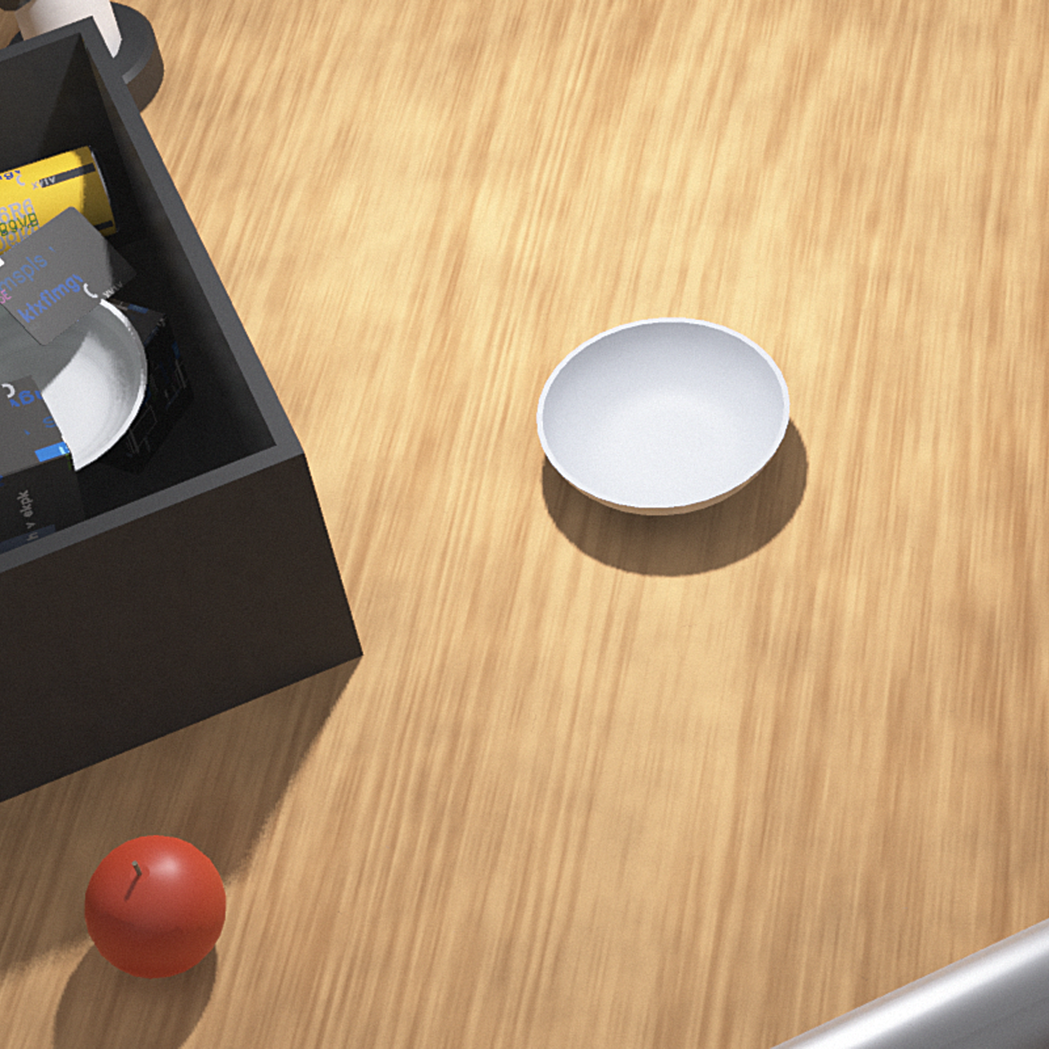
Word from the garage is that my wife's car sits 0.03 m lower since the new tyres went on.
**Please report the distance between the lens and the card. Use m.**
1.27 m.

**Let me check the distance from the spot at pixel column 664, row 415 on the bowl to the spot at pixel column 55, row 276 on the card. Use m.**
0.35 m.

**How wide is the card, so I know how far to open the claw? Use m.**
0.05 m.

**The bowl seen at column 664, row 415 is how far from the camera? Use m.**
1.3 m.

